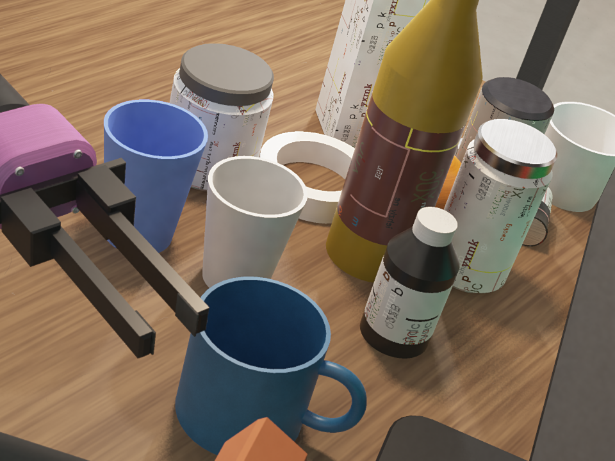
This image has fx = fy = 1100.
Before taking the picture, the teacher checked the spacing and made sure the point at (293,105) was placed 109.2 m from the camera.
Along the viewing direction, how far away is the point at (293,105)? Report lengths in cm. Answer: That 109.2 m doesn't fit this picture. I'd estimate 109.2 cm.
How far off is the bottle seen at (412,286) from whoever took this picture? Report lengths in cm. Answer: Approx. 79.3 cm.
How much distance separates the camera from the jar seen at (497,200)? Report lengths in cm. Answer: Approx. 85.5 cm.
